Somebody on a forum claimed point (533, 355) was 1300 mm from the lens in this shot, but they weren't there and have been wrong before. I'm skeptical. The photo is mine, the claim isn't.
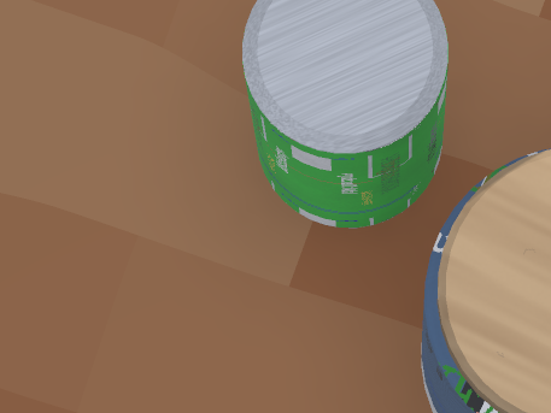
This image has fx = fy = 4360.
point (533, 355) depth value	1093 mm.
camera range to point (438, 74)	1118 mm.
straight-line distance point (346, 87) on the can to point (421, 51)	21 mm.
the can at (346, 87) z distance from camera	1116 mm.
